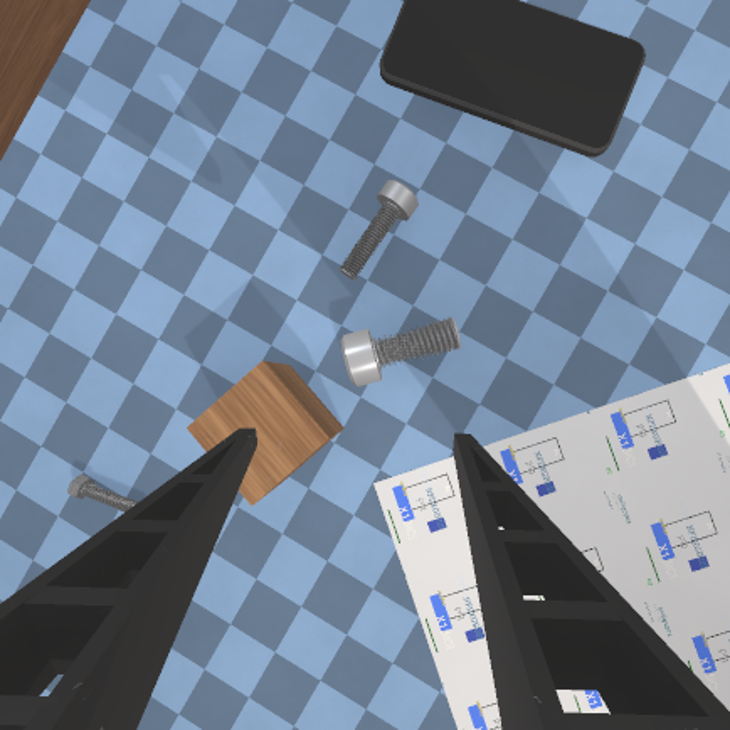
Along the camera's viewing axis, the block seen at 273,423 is 220 millimeters out.
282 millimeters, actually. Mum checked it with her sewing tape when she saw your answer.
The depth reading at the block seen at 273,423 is 282 millimeters.
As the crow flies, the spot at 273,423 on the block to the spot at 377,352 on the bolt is 88 millimeters.
